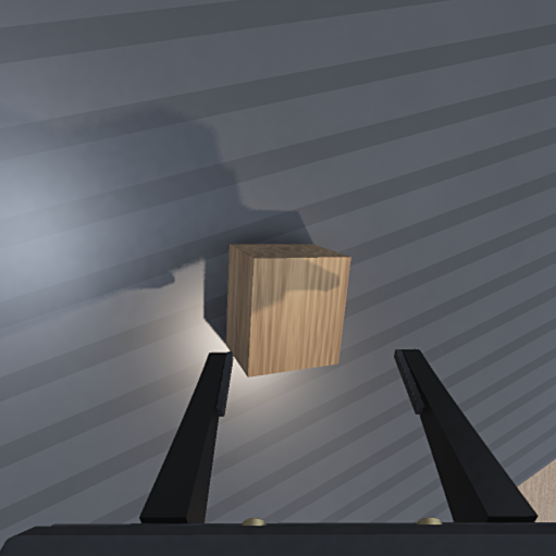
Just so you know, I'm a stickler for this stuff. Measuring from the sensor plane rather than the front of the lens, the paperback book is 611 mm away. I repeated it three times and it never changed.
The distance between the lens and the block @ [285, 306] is 156 mm.
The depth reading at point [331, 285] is 162 mm.
